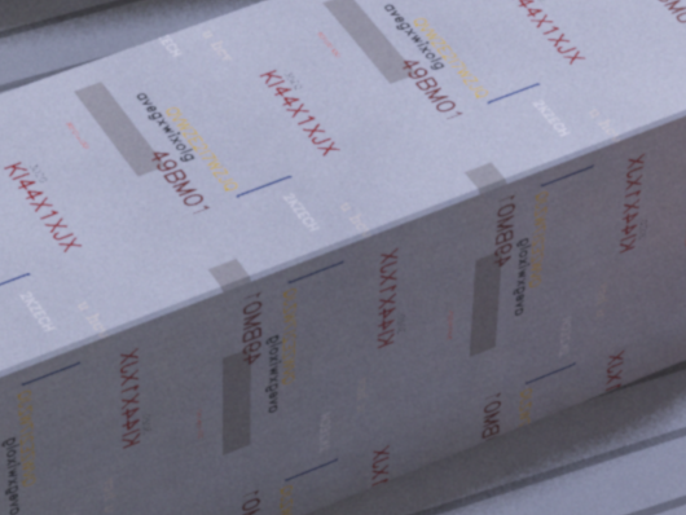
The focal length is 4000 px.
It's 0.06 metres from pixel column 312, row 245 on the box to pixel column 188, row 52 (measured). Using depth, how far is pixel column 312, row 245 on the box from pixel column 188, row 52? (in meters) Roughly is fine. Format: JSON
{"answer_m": 0.06}
